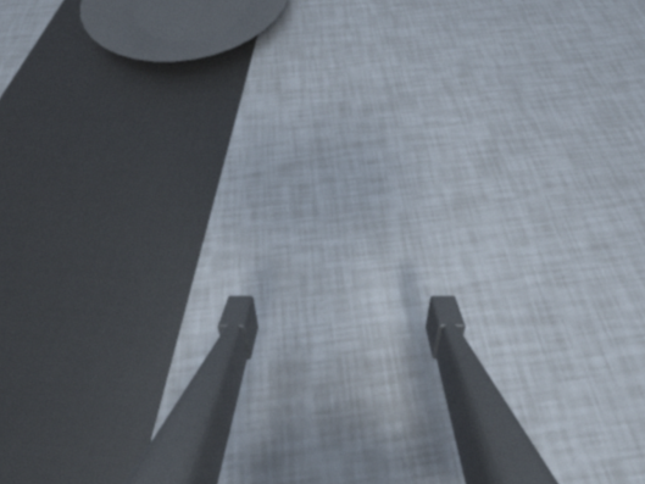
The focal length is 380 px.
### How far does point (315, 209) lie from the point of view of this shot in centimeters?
27.6 cm

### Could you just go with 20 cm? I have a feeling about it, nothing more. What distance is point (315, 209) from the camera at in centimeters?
27.6 cm

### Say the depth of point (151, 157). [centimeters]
30.4 cm

